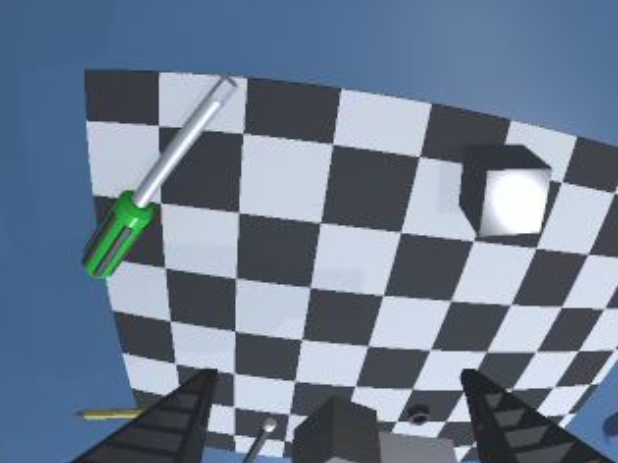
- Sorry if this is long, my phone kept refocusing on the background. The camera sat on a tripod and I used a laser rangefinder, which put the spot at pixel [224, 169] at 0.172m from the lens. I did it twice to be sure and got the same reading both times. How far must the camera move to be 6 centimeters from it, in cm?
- 11.2 centimeters.
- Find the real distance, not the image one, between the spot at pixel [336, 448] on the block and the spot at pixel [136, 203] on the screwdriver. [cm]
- Roughly 16.8 centimeters.
